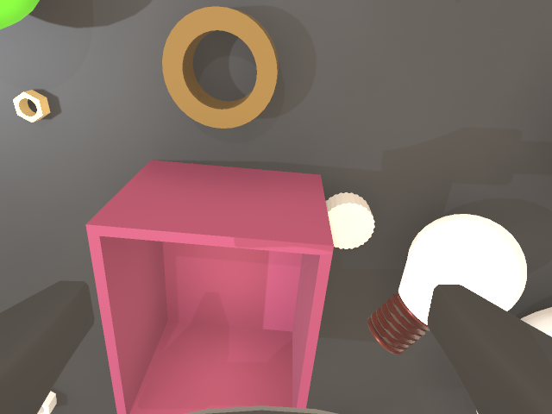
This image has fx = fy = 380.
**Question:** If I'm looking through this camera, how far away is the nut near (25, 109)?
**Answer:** 18.8 cm.

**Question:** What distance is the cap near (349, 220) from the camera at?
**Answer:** 19.7 cm.

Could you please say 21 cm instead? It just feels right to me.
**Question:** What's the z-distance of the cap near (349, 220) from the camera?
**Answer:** 19.7 cm.

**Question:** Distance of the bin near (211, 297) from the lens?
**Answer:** 23.6 cm.

